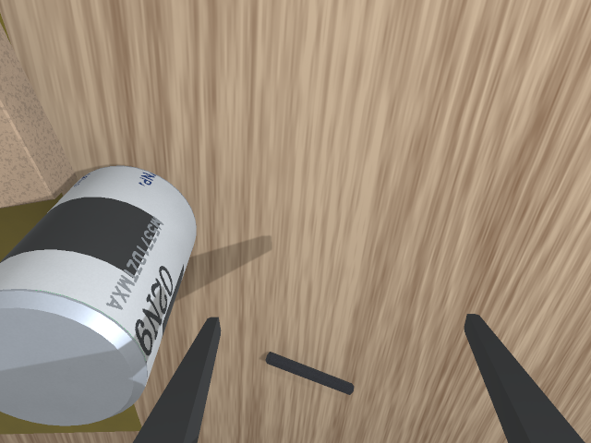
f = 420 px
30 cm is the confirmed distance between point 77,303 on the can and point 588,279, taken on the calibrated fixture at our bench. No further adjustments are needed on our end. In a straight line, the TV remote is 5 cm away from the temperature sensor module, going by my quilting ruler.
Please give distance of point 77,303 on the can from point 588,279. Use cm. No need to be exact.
It's 30 cm.
